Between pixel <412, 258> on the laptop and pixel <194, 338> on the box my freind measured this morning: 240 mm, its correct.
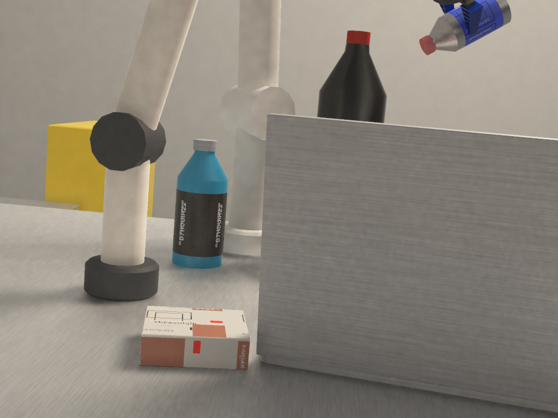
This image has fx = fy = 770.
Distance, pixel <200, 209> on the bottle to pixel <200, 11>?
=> 4529 mm
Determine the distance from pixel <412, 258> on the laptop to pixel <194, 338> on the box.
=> 240 mm
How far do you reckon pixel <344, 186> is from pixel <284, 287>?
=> 129 mm
